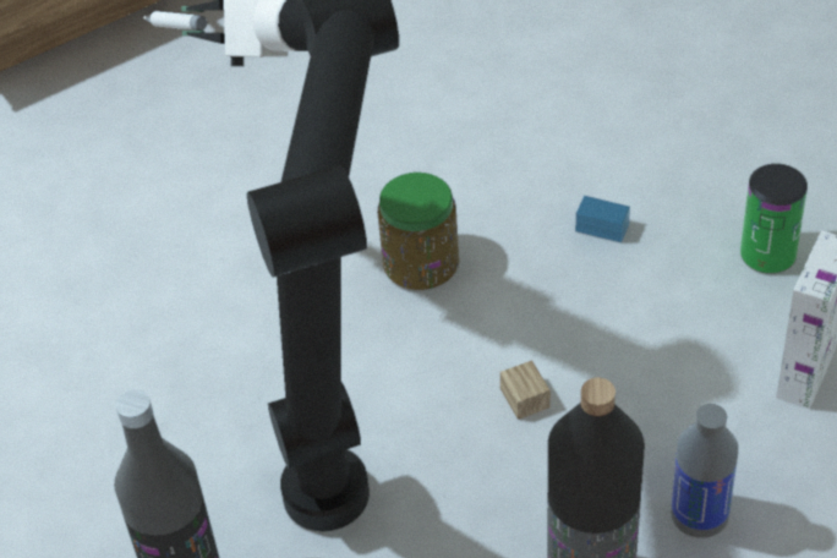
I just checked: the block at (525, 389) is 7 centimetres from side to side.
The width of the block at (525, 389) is 7 centimetres.
